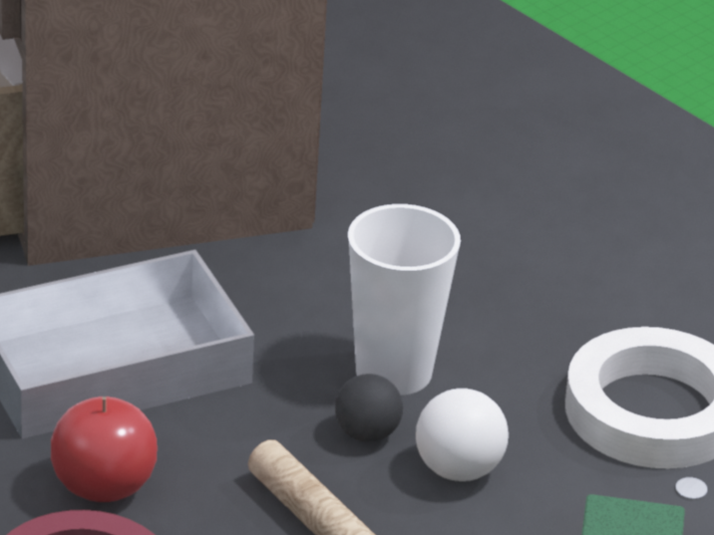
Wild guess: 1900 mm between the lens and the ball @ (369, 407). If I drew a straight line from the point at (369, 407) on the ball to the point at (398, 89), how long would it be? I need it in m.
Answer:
0.42 m.
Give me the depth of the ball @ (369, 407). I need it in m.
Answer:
1.93 m.
